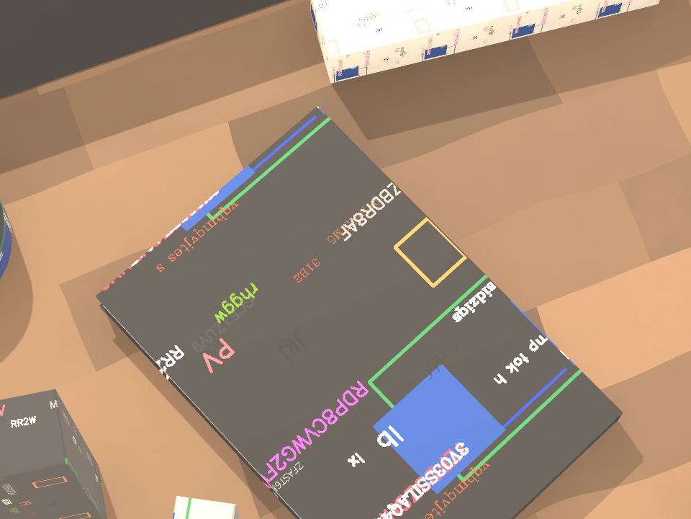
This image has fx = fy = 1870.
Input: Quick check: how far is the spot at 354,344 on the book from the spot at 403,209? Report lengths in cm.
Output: Around 8.1cm, point to point.
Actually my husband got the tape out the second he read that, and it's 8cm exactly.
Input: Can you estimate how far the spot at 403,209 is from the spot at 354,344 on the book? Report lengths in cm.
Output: According to the information above, 8cm.
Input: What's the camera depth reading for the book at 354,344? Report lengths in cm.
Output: 98.1cm.
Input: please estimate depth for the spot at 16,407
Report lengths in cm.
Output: 81.8cm from the camera.
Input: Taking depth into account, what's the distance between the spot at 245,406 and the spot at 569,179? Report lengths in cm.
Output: I get 22.2cm.
